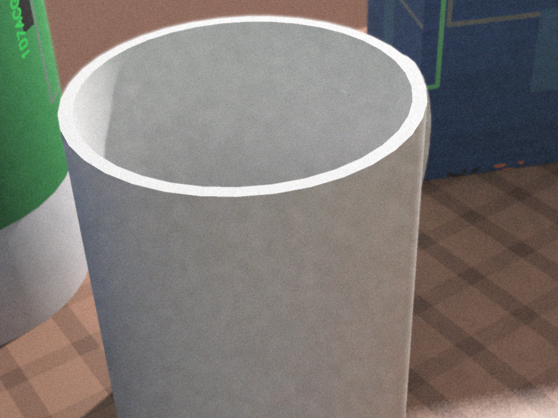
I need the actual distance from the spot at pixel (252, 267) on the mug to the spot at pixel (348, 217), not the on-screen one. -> Close to 2.1 cm.
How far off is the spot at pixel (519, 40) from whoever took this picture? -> It's about 31.8 cm away.
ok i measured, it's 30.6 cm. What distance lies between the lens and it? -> It's 30.6 cm away.
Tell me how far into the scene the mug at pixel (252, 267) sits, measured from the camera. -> Depth: 17 cm.
